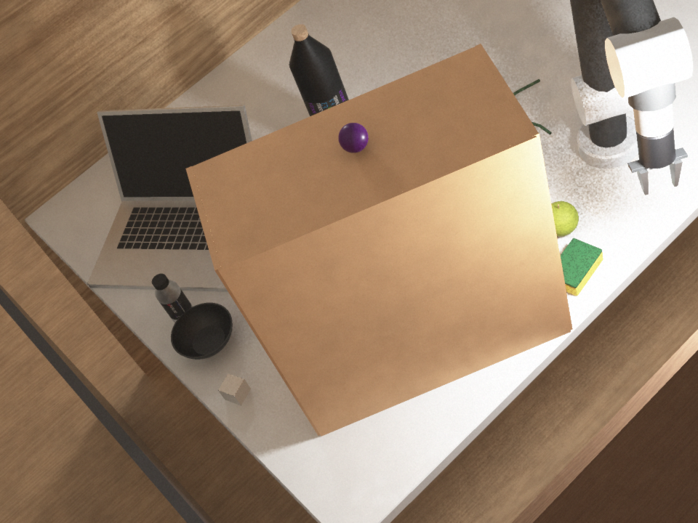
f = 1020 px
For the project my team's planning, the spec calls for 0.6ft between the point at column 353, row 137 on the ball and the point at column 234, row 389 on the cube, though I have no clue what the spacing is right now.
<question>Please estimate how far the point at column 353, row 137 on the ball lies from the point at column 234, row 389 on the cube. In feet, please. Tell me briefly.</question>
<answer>Looks like 2ft.</answer>
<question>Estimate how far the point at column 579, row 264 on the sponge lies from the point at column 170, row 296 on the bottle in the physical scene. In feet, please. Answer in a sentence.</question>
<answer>That's roughly 2.5ft.</answer>
